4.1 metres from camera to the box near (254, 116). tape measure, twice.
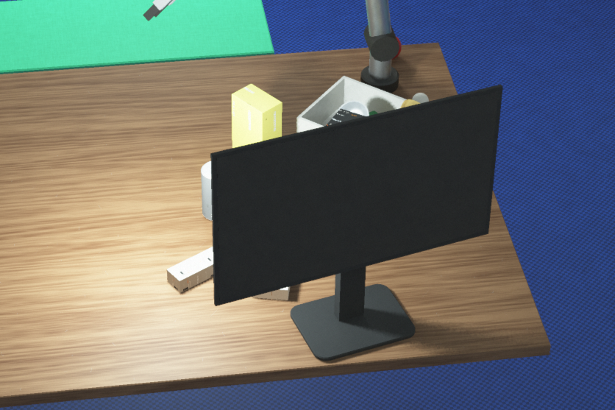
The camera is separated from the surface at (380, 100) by 4.31 metres.
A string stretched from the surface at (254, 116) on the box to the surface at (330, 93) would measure 0.27 metres.
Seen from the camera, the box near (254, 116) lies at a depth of 4.1 metres.
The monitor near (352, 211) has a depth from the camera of 3.59 metres.
